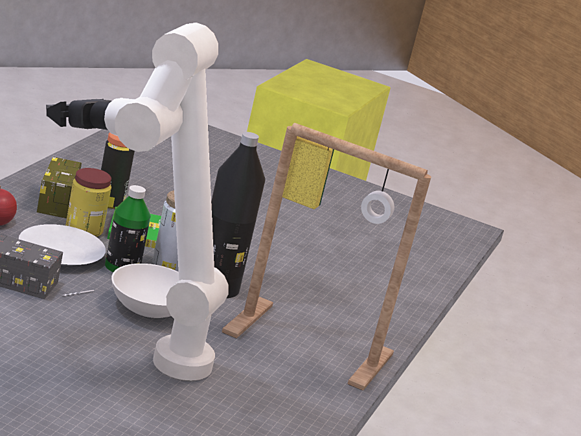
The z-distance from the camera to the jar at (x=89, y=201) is 2.6 meters.
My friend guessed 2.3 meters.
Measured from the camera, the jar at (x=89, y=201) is 2.6 meters away.
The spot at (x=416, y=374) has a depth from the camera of 4.2 meters.
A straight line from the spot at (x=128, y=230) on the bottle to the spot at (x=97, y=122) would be 0.4 meters long.
